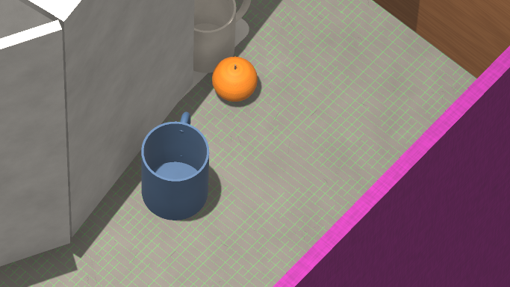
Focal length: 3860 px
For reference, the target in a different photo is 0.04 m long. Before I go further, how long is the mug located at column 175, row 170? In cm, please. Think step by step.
Distance ≈ 506.5 cm
Endpoints: (175, 122), (175, 220)
Apparent size = 220 - 122 = 98 px
Real size = distance * apparent size / focal length = 506.5 * 98 / 3860 = 12.9 cm
